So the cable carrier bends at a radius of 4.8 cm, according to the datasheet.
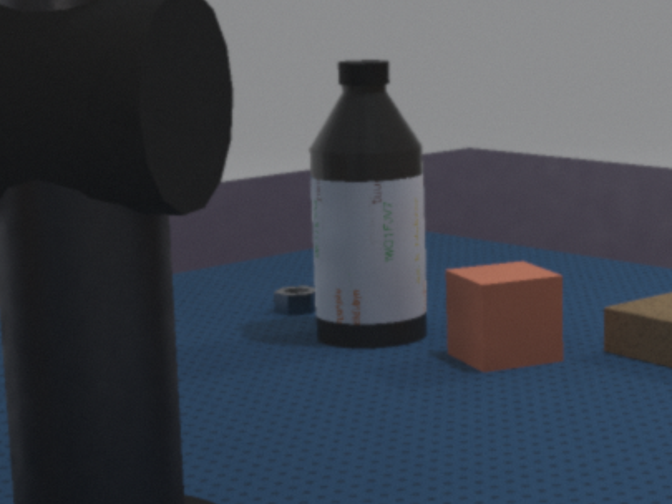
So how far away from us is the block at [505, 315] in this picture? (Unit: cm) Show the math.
Physical size: about 6.7 cm
Opposite edges: (447, 317), (561, 317)
Apparent size = 561 - 447 = 114 px
Focal length: about 1640 px
Distance = focal length * physical size / apparent size = 1640 * 6.7 / 114 = 96.4 cm
